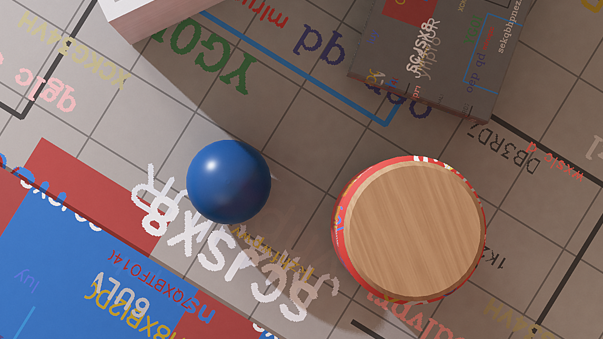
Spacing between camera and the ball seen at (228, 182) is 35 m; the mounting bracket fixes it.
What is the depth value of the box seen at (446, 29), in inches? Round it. Approximately 36 inches.
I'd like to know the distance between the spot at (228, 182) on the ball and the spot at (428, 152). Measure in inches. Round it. About 4 inches apart.
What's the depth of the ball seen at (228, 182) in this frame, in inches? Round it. It looks closer to 35 inches, so I'd double-check that 35 m.
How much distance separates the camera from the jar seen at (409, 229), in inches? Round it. Looks like 31 inches.
